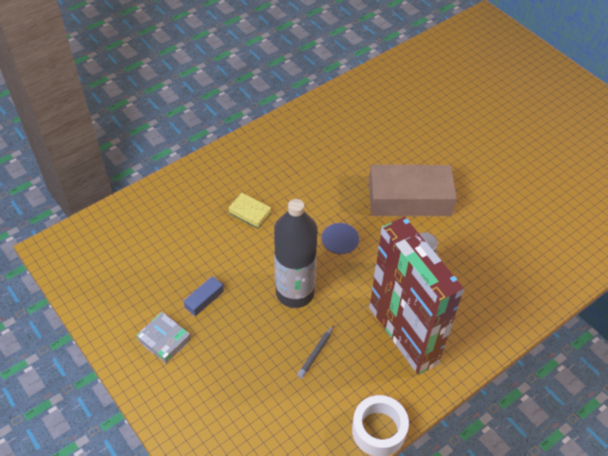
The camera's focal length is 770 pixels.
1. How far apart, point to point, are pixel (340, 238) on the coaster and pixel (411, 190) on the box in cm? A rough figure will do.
20
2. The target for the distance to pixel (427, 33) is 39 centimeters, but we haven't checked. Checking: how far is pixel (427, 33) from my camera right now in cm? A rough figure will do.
227
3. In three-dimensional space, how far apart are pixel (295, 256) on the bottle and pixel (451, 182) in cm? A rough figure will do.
50
